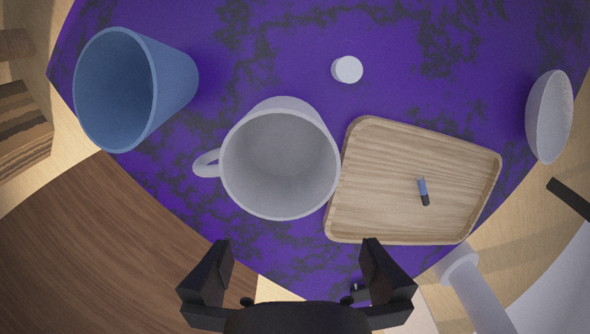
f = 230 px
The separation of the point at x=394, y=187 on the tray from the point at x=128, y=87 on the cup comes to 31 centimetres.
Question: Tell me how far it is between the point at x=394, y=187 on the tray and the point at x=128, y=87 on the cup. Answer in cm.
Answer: 31 centimetres

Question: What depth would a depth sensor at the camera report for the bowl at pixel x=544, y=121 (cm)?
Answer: 20.9 centimetres

